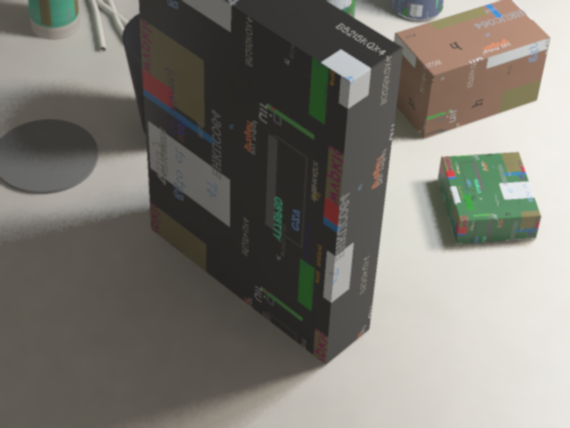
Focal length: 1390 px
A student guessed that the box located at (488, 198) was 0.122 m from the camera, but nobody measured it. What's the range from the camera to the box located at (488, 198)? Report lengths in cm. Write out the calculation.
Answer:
Actual size ~ 7.8 cm
Edges: (443, 200), (534, 194)
Apparent size = sqrt((534 - 443)**2 + (200 - 194)**2) = 91 px
Distance = focal length * actual size / apparent size = 1390 * 7.8 / 91 = 119.1 cm
